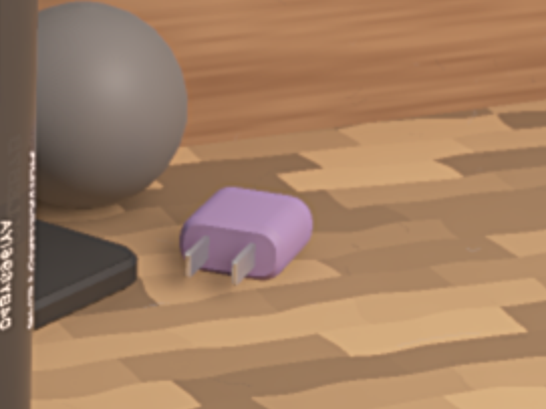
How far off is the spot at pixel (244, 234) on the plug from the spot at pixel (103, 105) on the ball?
53 millimetres

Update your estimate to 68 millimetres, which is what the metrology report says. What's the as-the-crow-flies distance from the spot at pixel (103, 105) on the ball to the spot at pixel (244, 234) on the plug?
68 millimetres

